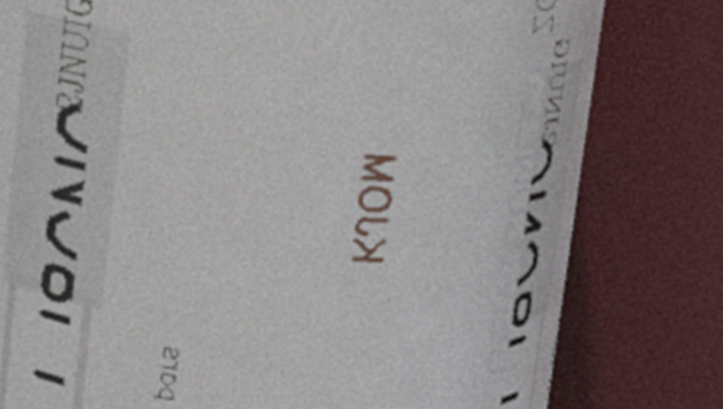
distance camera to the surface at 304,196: 24 centimeters.
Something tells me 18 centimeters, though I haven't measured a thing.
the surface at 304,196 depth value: 24 centimeters.
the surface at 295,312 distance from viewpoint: 25 centimeters.
